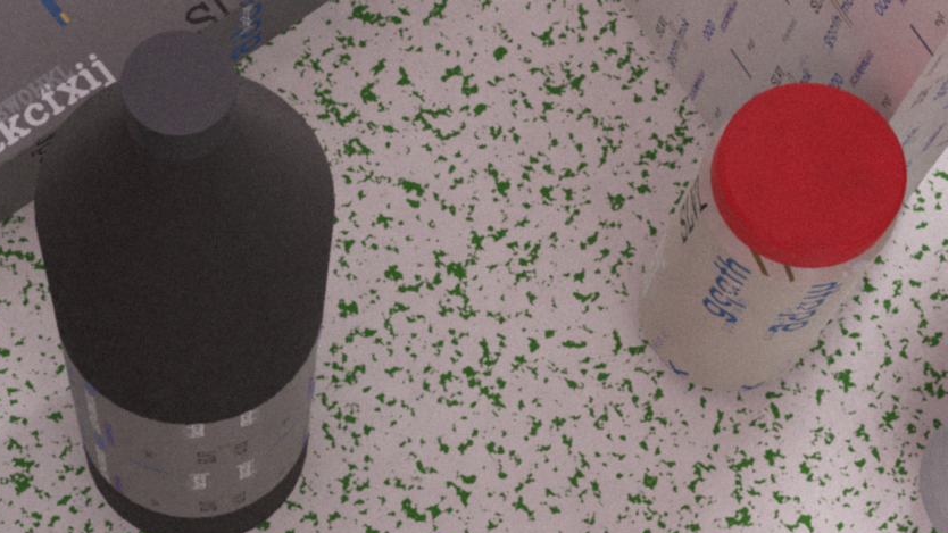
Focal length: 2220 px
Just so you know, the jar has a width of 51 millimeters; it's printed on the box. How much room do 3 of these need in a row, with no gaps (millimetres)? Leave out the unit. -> 153
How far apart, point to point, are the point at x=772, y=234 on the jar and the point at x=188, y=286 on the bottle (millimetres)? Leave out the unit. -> 171
